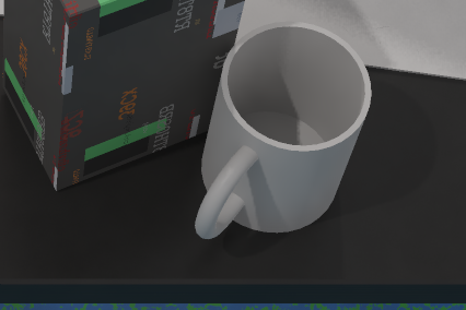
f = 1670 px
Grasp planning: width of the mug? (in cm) 7cm.
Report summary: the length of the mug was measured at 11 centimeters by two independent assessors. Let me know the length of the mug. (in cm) 11cm.
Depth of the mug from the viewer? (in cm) 86.8cm.
